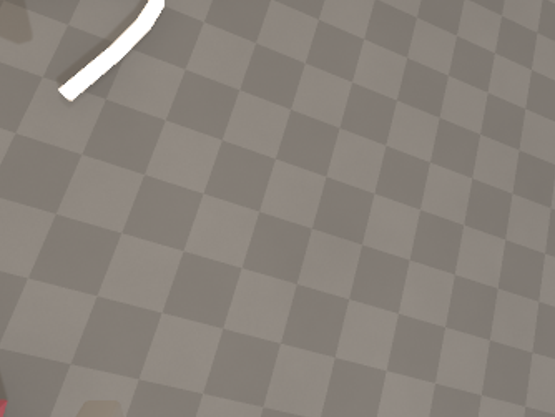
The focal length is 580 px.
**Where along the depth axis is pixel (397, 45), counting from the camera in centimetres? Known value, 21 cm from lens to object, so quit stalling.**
21 cm

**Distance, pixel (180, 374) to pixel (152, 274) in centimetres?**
3 cm

